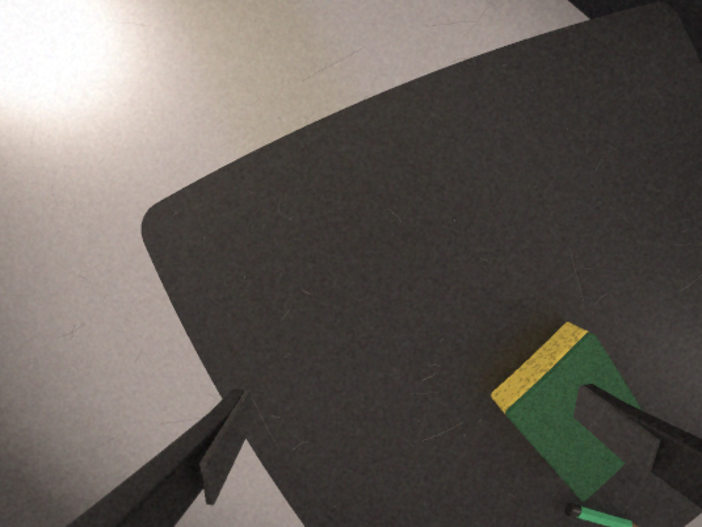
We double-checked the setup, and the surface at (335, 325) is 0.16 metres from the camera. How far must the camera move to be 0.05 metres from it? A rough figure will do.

Going by the figure you gave, it's 0.11 metres.

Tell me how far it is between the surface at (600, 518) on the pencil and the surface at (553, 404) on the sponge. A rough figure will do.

0.1 metres

